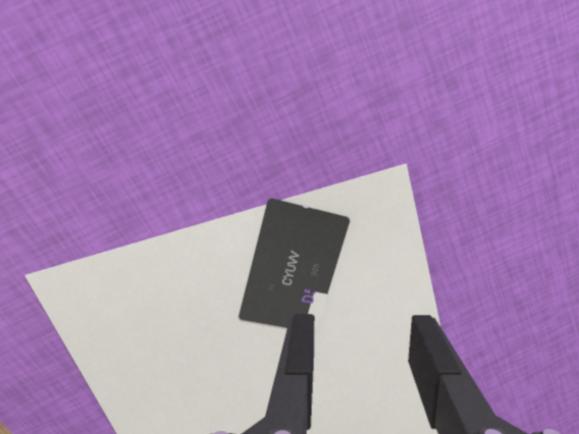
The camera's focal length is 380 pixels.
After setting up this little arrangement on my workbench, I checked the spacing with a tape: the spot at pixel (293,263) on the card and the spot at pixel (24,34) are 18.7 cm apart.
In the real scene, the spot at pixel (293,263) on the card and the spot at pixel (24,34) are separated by 18.7 cm, point to point.
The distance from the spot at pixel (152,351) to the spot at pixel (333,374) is 12.4 cm.
